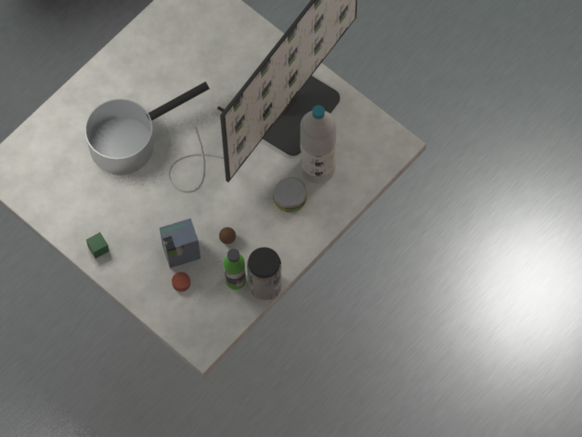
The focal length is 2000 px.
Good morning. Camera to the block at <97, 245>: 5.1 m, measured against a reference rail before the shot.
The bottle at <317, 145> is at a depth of 5.01 m.
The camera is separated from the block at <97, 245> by 5.1 m.
